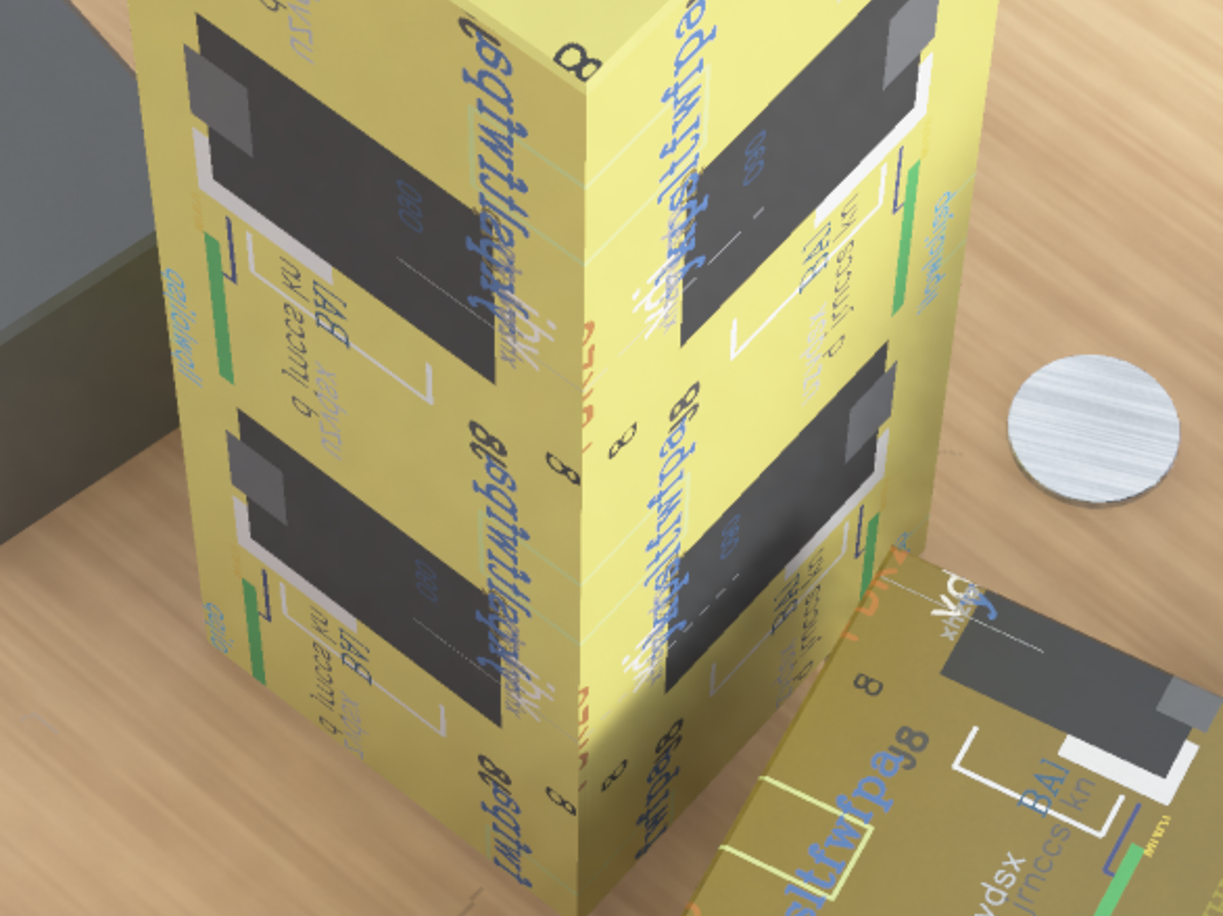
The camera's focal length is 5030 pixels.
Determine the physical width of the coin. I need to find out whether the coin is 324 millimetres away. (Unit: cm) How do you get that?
Depth ≈ 71.7 cm
Edges: (1006, 431), (1180, 431)
Apparent size = 1180 - 1006 = 174 px
True size = depth × apparent size / focal length = 71.7 × 174 / 5030 = 2.5 cm
